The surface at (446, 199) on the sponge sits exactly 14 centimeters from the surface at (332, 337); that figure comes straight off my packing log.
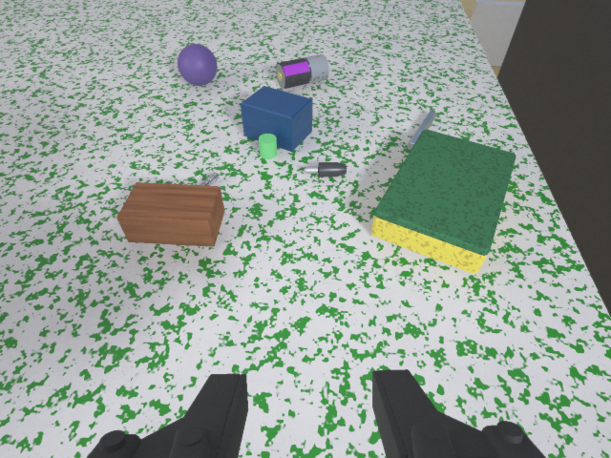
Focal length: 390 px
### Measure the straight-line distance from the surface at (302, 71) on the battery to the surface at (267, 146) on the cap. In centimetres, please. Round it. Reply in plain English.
I get 15 centimeters.

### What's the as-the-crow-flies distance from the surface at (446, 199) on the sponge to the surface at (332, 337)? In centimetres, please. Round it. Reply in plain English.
I'll go with the given 14 centimeters.

